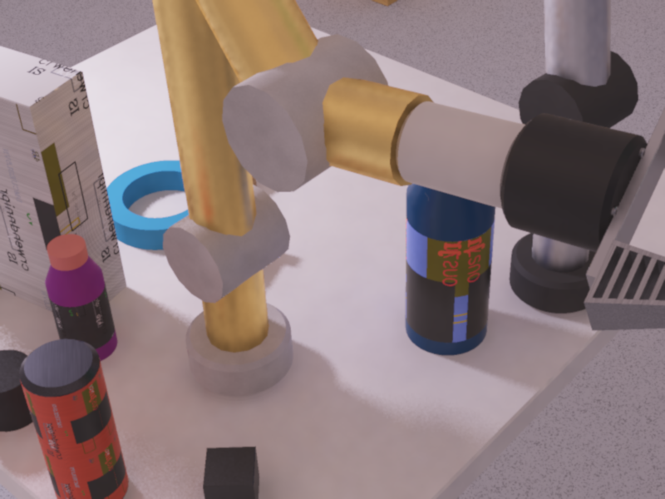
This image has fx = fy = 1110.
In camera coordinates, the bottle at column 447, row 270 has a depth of 0.855 m.
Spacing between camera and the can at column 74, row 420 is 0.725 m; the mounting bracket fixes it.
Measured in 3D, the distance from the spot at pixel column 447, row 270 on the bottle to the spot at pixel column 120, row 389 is 0.279 m.
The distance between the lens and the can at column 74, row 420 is 0.725 m.
